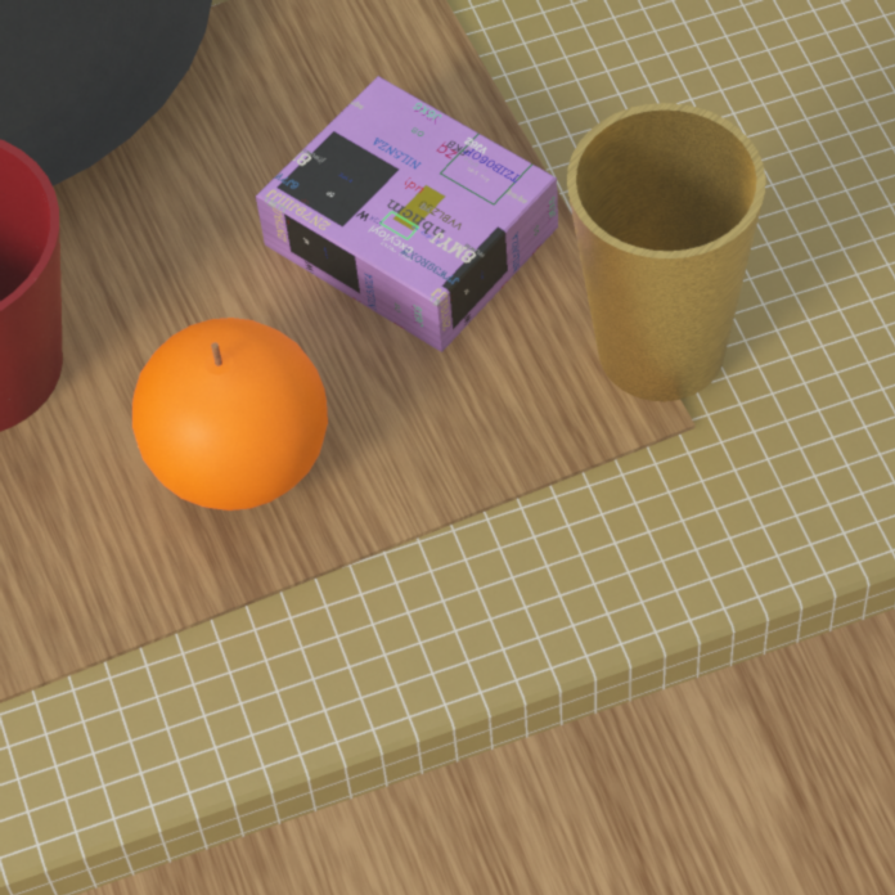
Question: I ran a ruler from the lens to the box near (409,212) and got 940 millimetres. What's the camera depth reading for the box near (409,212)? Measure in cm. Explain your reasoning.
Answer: Distance ≈ 94.0 cm, as given
No estimate is needed, so the answer is 94.0 cm.
